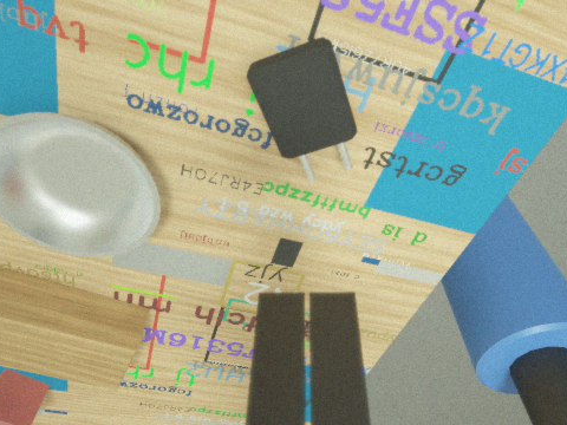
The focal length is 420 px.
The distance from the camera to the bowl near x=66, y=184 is 216 millimetres.
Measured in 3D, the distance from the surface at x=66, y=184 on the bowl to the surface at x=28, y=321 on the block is 87 millimetres.
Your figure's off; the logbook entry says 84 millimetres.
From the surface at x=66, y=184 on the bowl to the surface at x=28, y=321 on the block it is 84 millimetres.
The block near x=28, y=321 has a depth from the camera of 235 millimetres.
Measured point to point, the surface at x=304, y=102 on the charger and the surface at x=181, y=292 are 152 millimetres apart.
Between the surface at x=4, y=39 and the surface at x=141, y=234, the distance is 96 millimetres.
